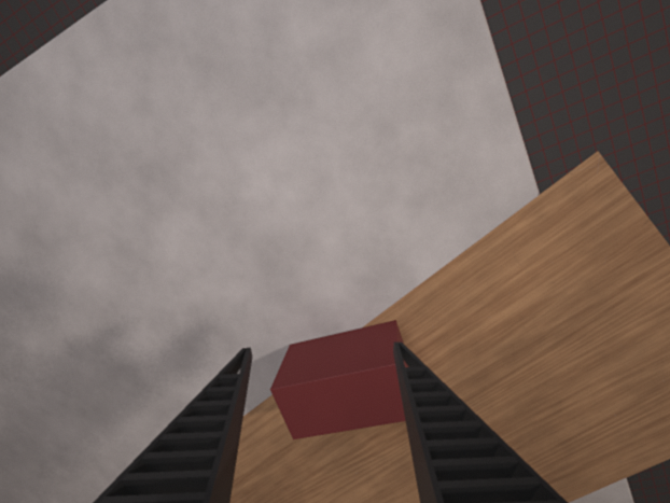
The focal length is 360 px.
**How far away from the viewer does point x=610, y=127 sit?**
80 cm

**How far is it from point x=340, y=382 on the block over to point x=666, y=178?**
97.4 cm

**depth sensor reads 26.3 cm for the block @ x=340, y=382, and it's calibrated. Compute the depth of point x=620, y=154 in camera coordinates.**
81.4 cm

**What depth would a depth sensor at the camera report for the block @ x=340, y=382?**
26.3 cm

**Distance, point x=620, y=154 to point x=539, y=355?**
76.7 cm

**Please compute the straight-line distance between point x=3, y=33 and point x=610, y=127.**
148.6 cm

